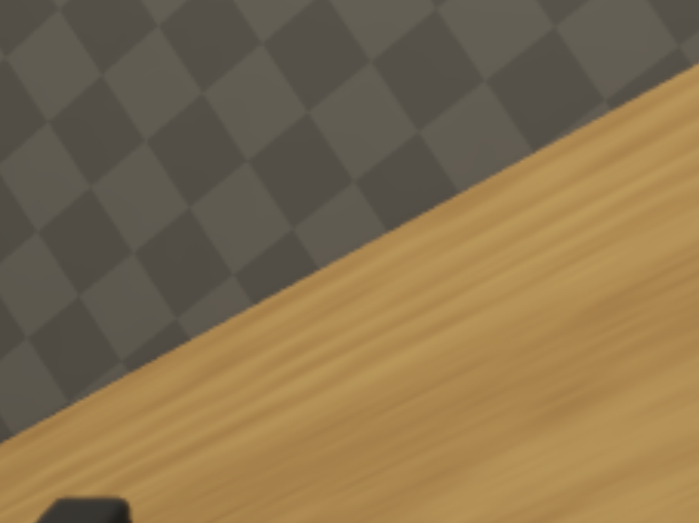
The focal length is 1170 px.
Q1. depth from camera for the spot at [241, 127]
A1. 27.8 cm

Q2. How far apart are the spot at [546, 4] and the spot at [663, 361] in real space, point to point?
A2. 8 cm

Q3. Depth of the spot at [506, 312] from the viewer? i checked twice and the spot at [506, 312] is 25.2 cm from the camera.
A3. 25.2 cm

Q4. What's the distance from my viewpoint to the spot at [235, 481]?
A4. 28.4 cm

